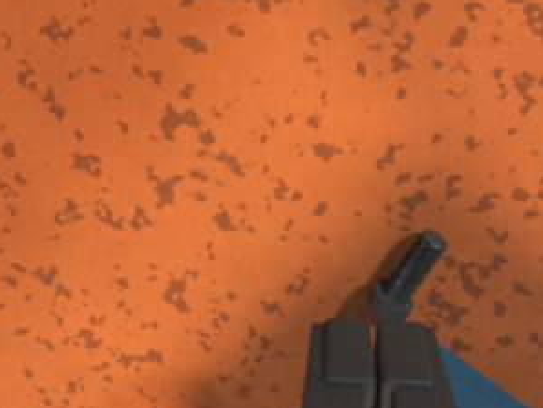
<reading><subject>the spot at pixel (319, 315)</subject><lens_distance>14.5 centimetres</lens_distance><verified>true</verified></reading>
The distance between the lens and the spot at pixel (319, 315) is 14.5 centimetres.
